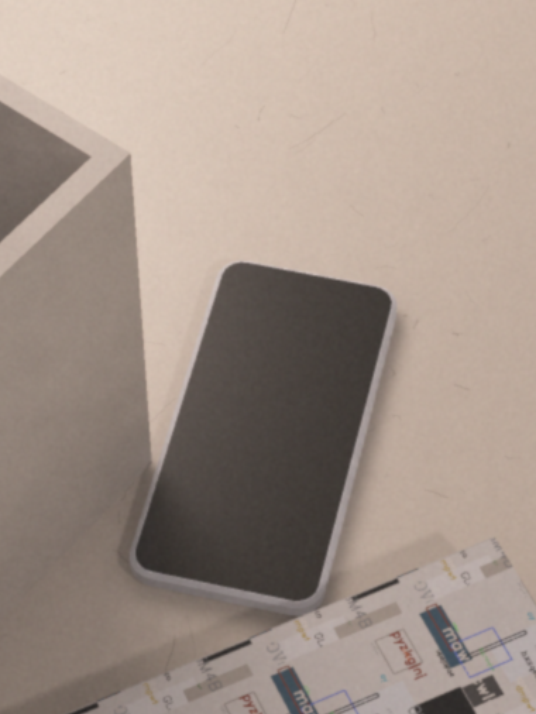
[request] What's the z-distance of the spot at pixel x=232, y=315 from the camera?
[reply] approximately 90.2 cm
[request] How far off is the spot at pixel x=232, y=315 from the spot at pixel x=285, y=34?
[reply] approximately 15.1 cm
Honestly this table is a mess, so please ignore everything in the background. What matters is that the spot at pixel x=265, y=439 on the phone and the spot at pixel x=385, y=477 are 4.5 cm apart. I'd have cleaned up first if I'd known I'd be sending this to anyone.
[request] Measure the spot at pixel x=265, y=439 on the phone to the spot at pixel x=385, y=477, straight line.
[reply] 4.5 cm
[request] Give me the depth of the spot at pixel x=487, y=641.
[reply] approximately 79.8 cm
